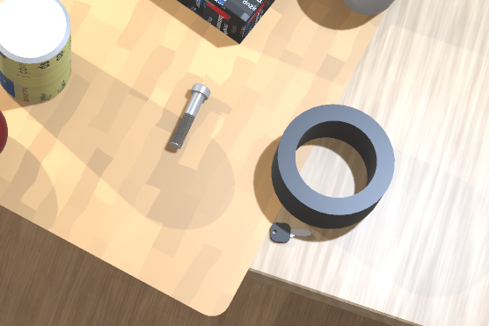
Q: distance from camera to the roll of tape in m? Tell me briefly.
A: It's roughly 1.38 m from the lens.
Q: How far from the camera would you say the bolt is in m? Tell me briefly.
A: Its depth is about 1.4 m.
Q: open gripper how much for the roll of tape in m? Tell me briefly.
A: Somewhere near 0.11 m.
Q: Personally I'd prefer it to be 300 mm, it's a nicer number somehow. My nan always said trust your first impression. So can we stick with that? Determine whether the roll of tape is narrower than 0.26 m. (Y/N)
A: Y
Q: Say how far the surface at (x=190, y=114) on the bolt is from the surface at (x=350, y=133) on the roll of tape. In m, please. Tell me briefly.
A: I'd say 0.15 m.
